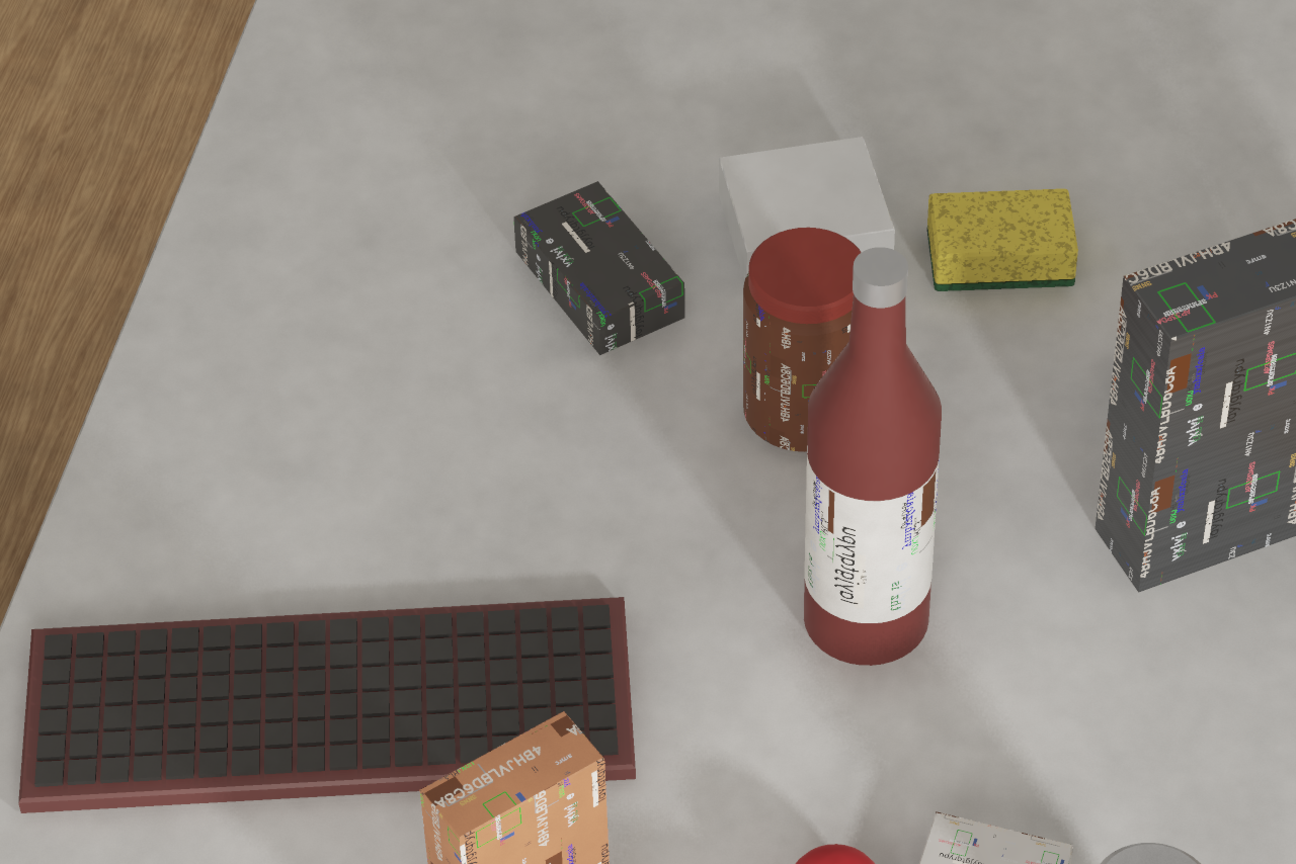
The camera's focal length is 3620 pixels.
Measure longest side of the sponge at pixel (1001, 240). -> Around 0.1 m, longest side.
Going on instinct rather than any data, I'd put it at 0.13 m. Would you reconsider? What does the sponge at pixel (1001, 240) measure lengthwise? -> Around 0.1 m, longest side.
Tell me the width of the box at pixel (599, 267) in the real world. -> 0.07 m
